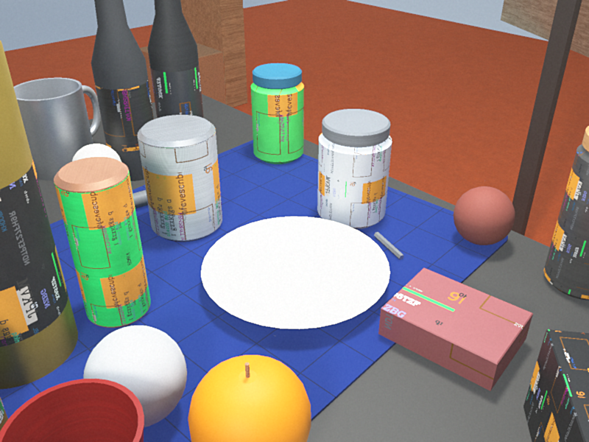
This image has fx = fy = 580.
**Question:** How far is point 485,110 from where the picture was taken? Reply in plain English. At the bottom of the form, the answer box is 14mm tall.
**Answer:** 3402mm.

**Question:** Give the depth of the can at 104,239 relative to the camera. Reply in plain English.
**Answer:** Somewhere near 430mm.

